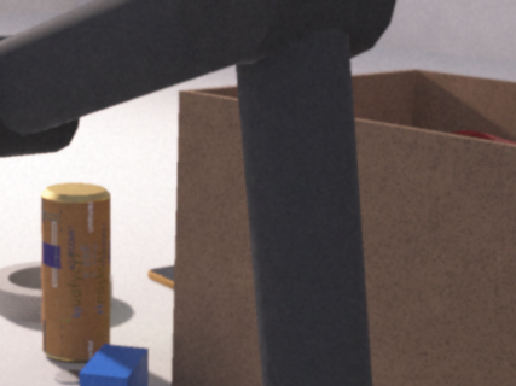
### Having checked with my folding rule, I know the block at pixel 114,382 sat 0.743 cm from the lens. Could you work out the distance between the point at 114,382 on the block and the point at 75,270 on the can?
0.119 m

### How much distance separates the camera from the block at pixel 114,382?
I think there's been a mix-up: it looks like 0.743 m, not 0.743 cm.

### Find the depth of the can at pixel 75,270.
0.823 m

